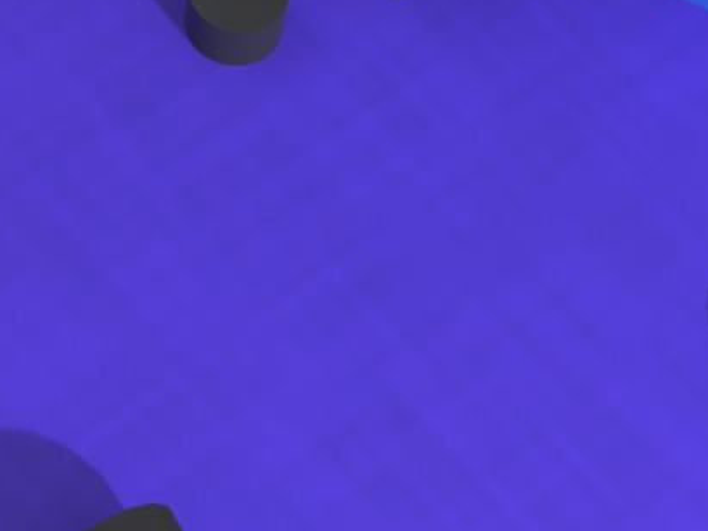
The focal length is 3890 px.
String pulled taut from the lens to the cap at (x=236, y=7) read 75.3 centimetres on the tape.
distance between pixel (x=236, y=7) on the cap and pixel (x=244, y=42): 0.7 centimetres.
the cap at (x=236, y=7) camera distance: 75.3 centimetres.
